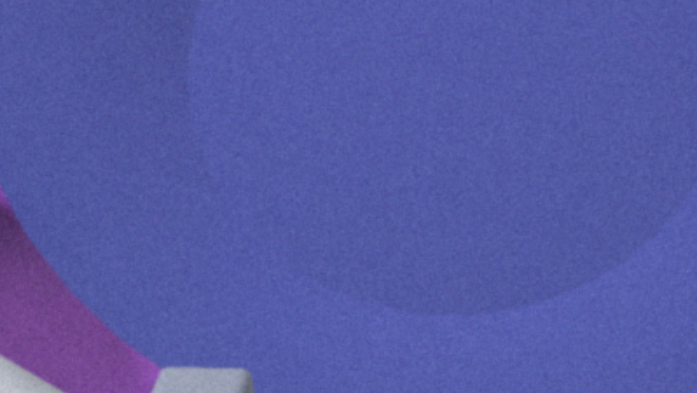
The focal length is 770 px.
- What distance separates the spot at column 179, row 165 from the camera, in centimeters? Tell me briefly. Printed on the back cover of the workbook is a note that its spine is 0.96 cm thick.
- The spot at column 179, row 165 is at a depth of 23.7 cm.
